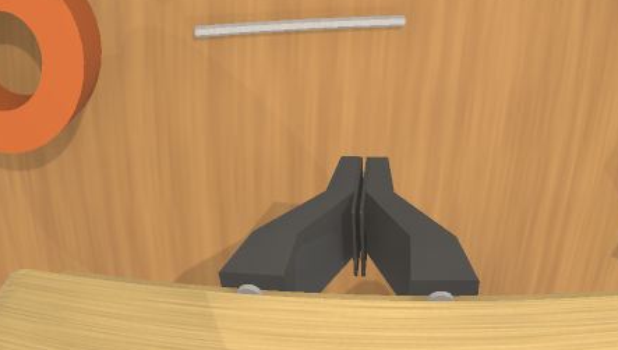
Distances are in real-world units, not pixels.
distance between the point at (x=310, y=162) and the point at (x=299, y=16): 2 in
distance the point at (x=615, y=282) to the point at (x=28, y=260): 10.2 in
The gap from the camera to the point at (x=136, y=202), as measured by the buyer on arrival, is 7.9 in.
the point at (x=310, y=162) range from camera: 7.8 in
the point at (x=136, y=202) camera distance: 7.9 in
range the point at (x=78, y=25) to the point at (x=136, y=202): 2.7 in
